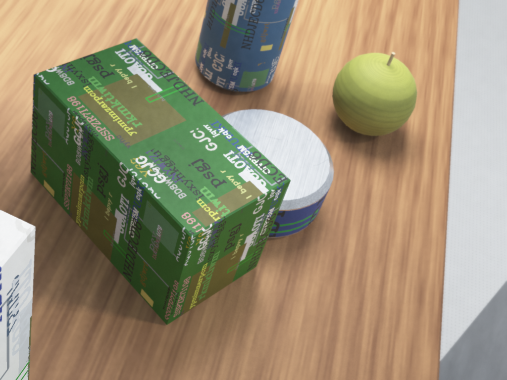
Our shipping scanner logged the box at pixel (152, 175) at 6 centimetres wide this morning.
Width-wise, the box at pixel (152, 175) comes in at 6 centimetres.
